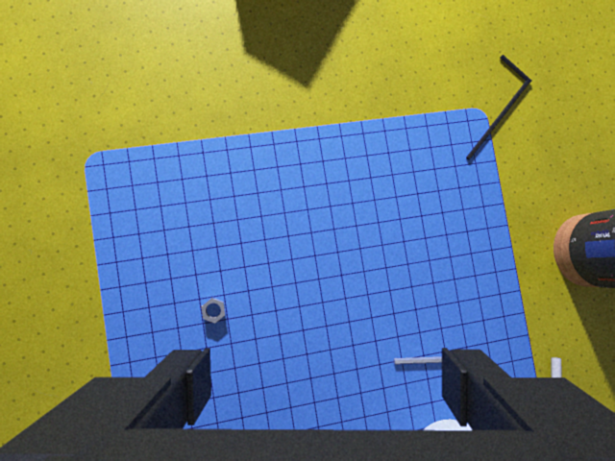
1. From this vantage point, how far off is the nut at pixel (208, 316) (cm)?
26.5
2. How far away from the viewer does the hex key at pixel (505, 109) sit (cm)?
30.7
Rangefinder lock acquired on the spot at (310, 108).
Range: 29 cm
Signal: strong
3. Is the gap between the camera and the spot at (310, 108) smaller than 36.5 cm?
Yes
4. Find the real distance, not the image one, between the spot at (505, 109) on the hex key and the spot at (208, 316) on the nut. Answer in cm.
23.7
